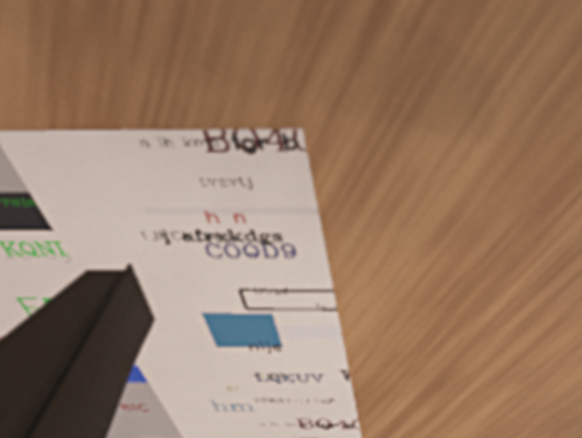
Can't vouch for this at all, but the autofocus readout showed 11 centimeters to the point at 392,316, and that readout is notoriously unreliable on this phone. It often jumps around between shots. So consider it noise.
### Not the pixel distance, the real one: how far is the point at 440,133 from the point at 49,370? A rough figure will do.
7 centimeters

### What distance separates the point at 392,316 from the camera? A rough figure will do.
15 centimeters

